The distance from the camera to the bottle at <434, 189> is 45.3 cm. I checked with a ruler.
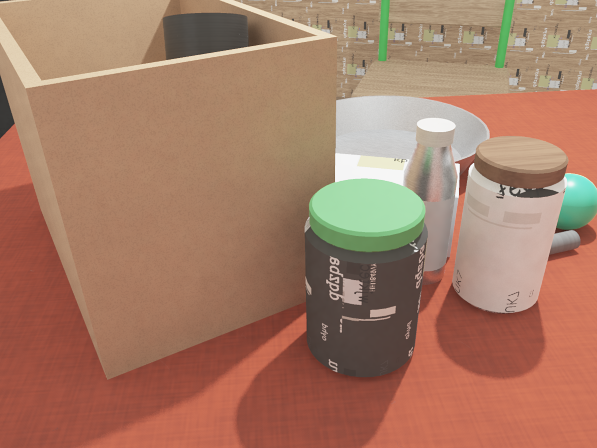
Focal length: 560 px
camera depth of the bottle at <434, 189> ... 45.3 cm
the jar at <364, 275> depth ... 35.7 cm
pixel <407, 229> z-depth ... 35.1 cm
